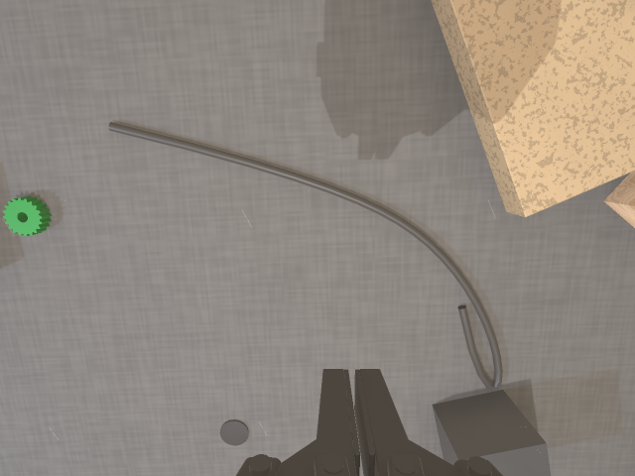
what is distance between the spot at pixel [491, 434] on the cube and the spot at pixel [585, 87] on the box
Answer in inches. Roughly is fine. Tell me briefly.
roughly 10 inches
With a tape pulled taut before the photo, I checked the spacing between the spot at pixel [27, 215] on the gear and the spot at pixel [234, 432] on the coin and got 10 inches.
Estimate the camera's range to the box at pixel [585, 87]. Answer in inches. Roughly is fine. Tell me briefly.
Depth: 10 inches.
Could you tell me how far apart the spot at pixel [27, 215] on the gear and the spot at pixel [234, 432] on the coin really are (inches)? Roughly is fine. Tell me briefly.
Straight line: 10 inches.
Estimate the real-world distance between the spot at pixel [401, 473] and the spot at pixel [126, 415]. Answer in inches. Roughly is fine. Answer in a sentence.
It comes to 14 inches.
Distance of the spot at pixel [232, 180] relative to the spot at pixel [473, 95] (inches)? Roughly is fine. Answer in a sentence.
It comes to 7 inches.
